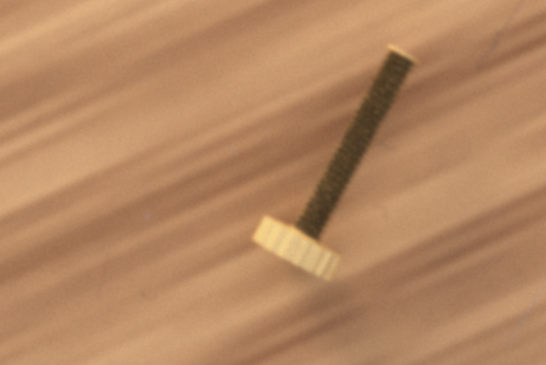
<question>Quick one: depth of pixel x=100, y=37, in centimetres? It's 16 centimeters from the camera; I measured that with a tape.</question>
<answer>16 cm</answer>
